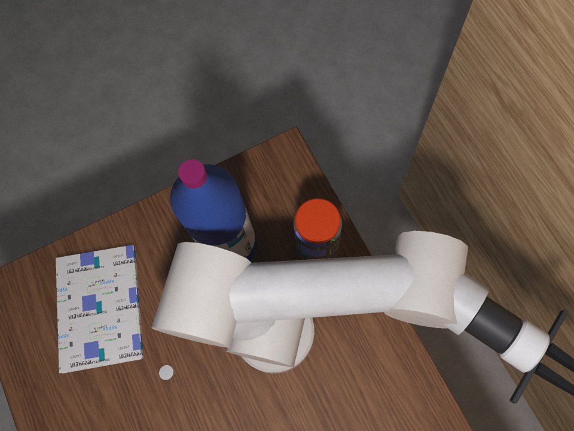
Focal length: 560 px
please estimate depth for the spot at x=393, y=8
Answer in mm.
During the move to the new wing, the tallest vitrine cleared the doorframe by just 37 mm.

2040 mm

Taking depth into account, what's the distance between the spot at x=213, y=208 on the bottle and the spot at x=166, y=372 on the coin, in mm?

329 mm

